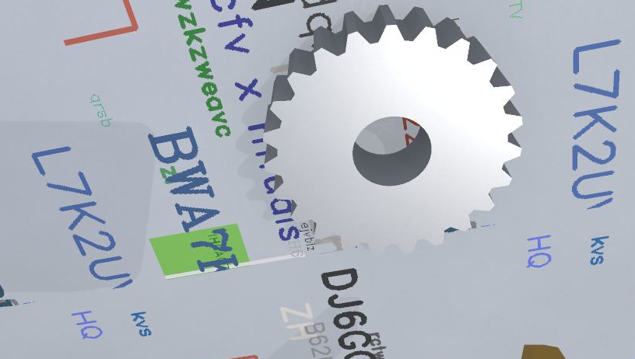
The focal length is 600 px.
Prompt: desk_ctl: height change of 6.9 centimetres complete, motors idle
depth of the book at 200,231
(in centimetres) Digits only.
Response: 13.7

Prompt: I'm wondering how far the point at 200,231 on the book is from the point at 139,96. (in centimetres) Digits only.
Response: 3.4

